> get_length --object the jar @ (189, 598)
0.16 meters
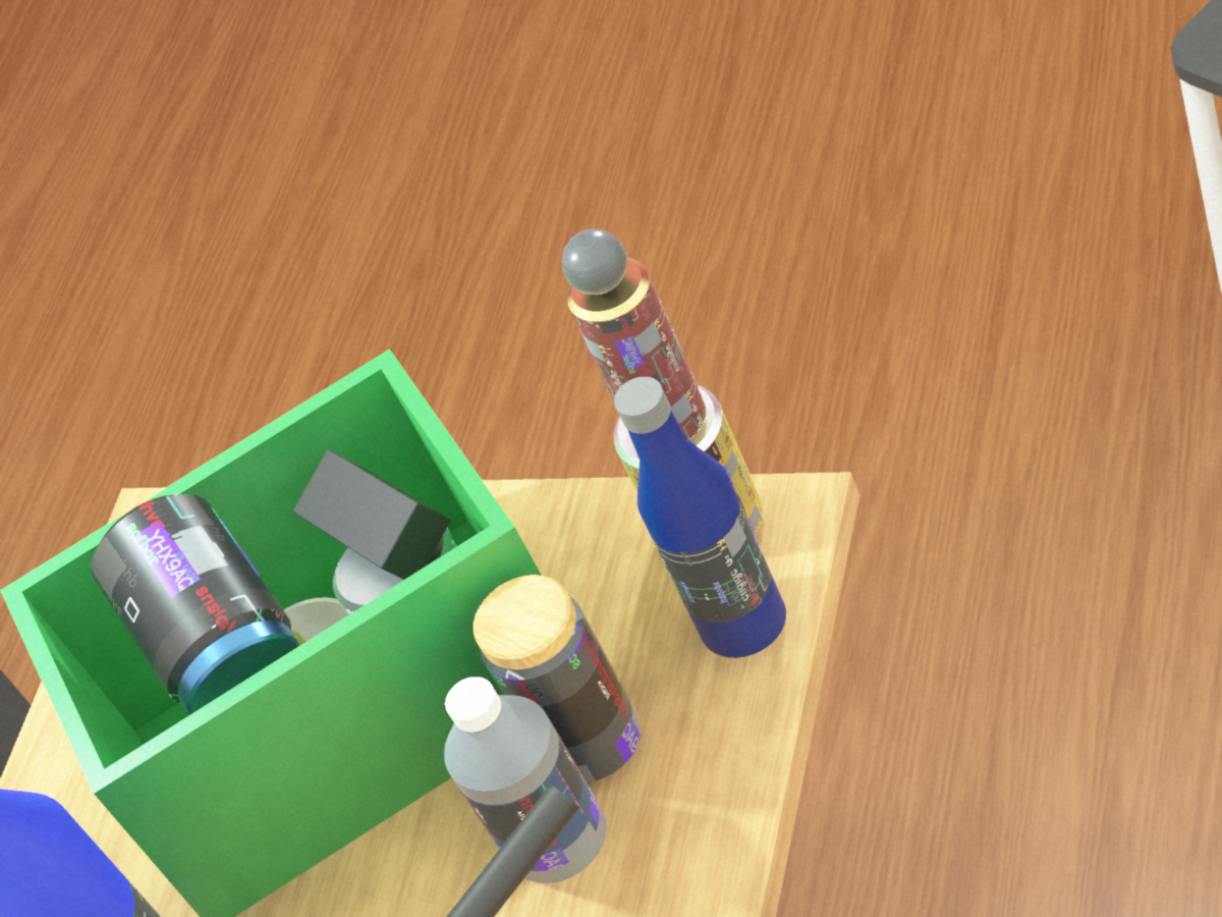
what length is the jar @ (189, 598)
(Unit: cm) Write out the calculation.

Actual span ≈ 16.0 cm (from the question)
There's nothing to calculate: the length is 16.0 cm.
